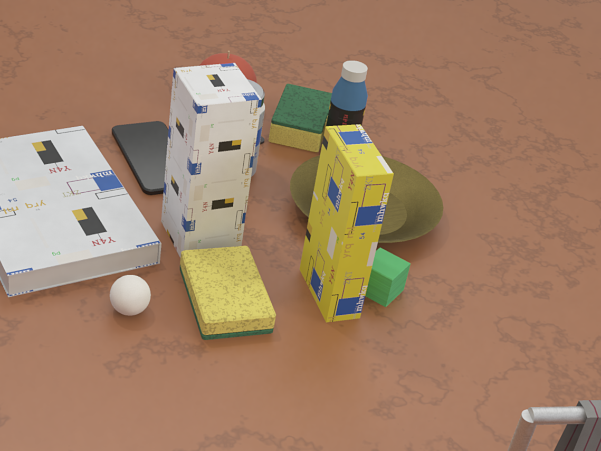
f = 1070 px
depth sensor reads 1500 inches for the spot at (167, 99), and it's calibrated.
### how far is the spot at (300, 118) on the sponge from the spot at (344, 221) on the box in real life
13.7 inches

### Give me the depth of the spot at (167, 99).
It looks closer to 55.3 inches, so I'd double-check that 1500 inches.

